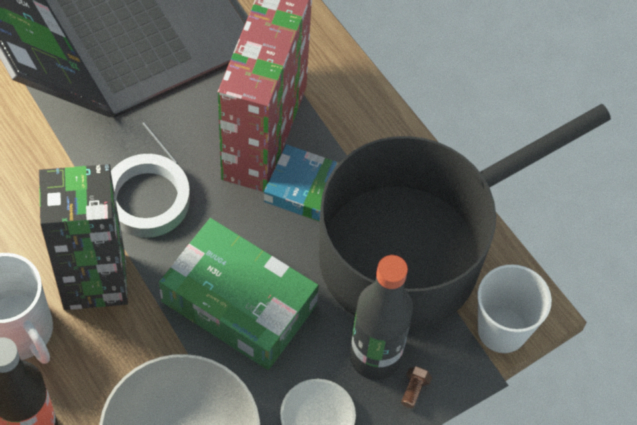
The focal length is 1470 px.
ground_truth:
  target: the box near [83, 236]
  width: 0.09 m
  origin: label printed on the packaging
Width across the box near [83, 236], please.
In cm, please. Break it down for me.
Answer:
True size = 9.0 cm (as stated)
There's nothing to calculate: the width is 9.0 cm.
